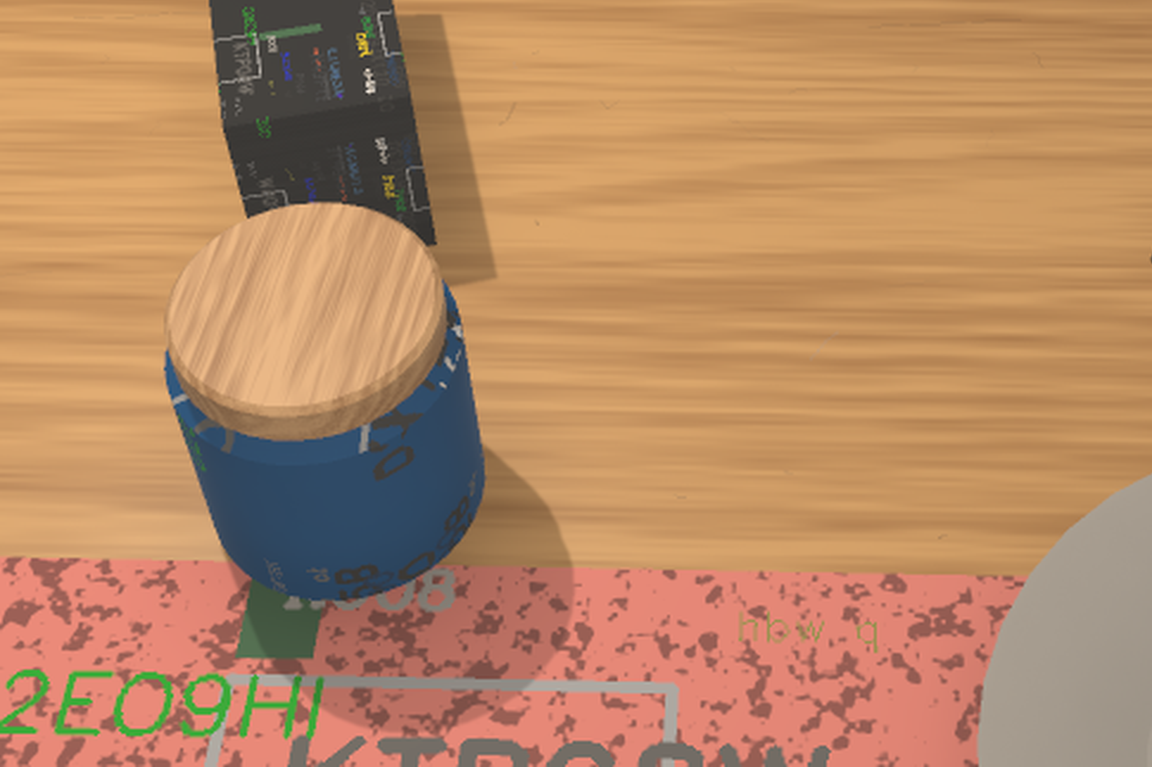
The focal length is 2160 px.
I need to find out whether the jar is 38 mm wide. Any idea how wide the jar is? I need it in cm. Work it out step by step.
Distance from the camera ≈ 61.7 cm
Edges: (189, 447), (466, 354)
Size in pixels = sqrt((466 - 189)^2 + (447 - 354)^2) = 292 px
Actual size = distance from the camera * size in pixels / focal length = 61.7 * 292 / 2160 = 8.3 cm
